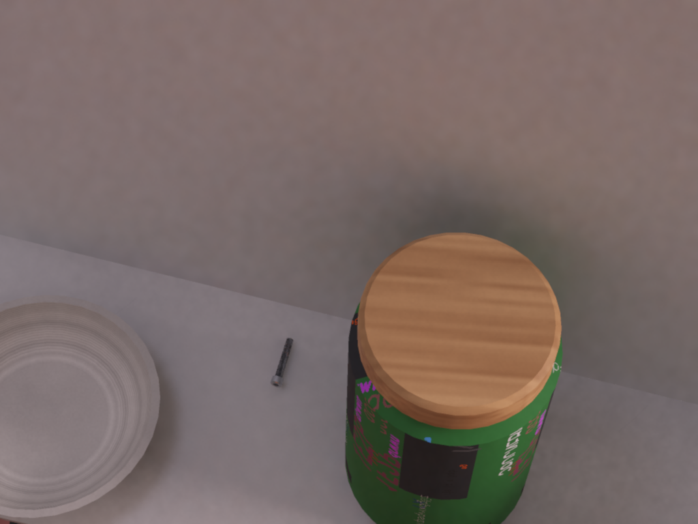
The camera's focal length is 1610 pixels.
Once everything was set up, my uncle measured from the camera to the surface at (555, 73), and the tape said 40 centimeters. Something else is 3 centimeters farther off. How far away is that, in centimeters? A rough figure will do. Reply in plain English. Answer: That comes to 43 centimeters.
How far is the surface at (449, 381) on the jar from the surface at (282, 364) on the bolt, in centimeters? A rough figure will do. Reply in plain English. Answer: The Euclidean distance from the surface at (449, 381) on the jar to the surface at (282, 364) on the bolt measures 13 centimeters.
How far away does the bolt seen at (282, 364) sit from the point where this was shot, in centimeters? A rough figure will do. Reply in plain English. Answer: The z-distance from the camera to the bolt seen at (282, 364) is 54 centimeters.
